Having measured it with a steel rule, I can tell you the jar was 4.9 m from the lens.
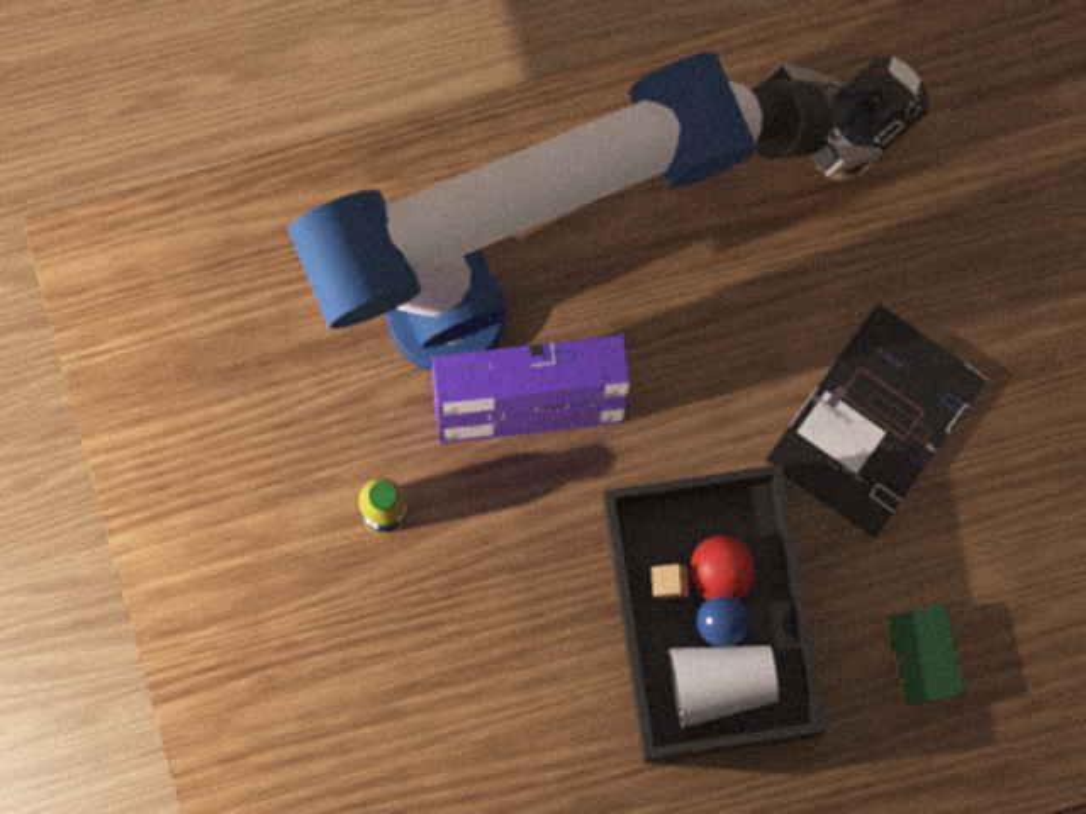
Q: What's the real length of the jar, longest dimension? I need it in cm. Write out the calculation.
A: Distance = 490.0 cm (from the question)
Edges: (835, 143), (915, 73)
Apparent span = √((915 − 835)² + (143 − 73)²) = 106 px
Focal length ≈ 4480 px
Actual span = distance × apparent span ÷ focal length = 490.0 × 106 ÷ 4480 = 11.6 cm
